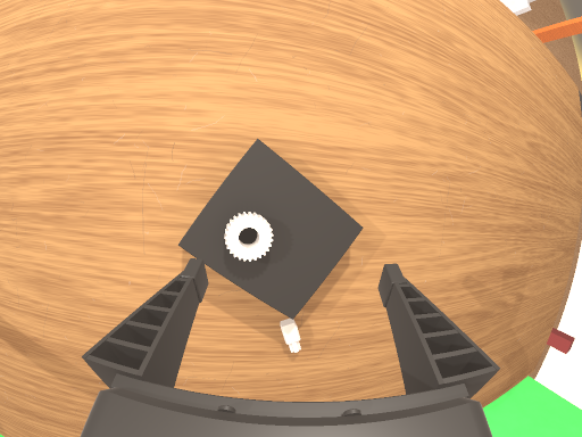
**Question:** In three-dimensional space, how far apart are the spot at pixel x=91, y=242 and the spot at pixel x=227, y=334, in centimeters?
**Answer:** 16.9 cm

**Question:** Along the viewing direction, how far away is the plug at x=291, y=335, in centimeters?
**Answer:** 26.4 cm

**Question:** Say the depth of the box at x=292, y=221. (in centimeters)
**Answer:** 23 cm

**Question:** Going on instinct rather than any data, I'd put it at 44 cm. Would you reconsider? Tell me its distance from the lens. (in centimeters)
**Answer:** 23 cm

